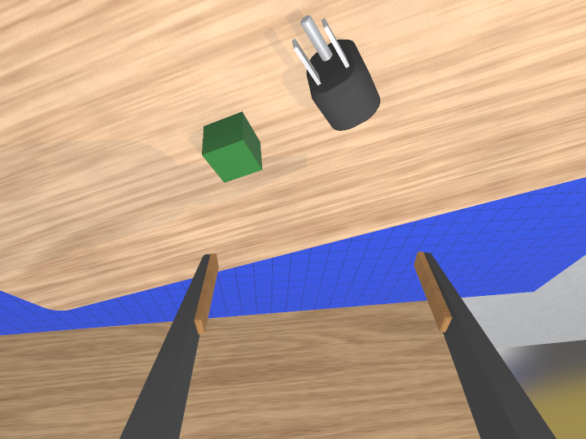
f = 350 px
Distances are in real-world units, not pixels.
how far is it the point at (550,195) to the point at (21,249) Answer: 39.3 centimetres
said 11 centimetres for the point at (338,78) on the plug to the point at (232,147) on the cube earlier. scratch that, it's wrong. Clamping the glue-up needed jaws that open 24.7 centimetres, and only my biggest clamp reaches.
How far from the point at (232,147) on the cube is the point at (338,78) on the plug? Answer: 5.9 centimetres
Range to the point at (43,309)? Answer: 33.1 centimetres
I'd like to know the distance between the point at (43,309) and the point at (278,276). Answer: 22.4 centimetres
